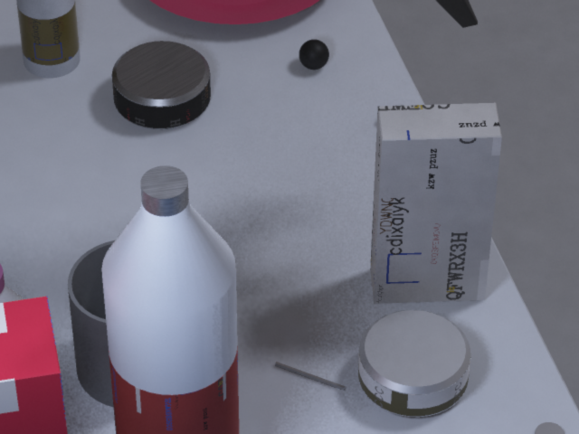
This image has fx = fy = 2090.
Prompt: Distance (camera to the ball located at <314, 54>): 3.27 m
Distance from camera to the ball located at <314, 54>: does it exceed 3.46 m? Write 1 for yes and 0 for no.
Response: 0

